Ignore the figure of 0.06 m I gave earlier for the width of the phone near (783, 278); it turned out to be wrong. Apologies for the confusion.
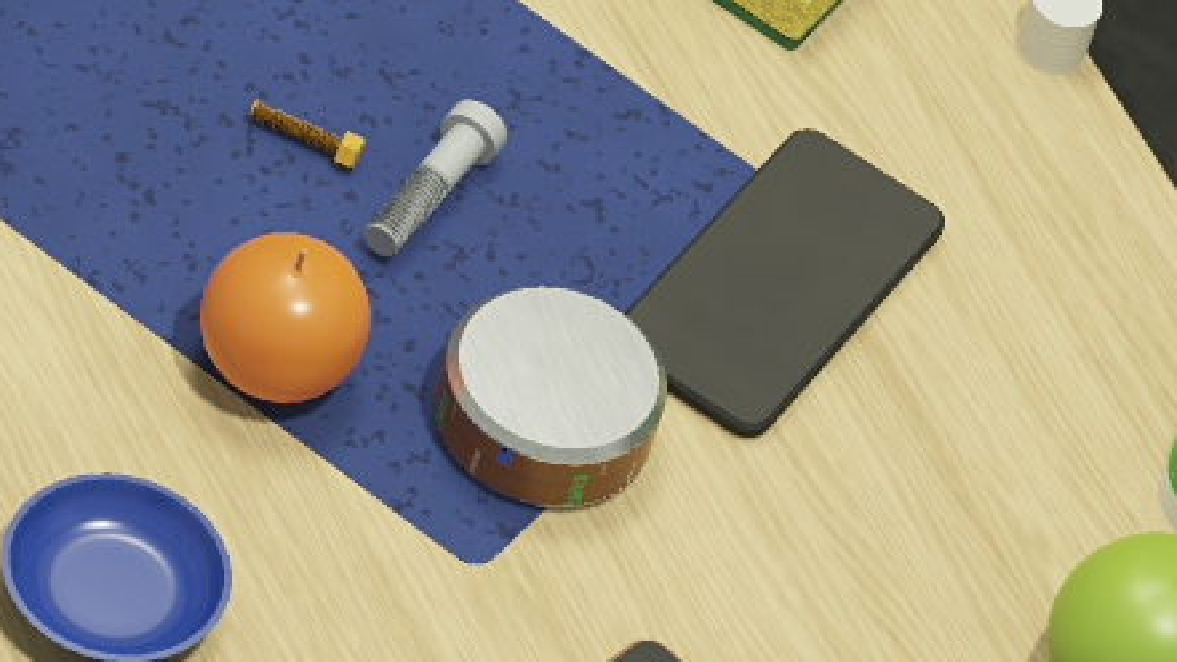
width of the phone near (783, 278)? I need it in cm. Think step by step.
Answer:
Depth ≈ 303.7 cm
Edge pixels: (713, 218), (847, 340)
Size in the image = sqrt((847 - 713)^2 + (340 - 218)^2) = 181 px
Focal length ≈ 7830 px
Physical size = depth * size in the image / focal length = 303.7 * 181 / 7830 = 7.0 cm
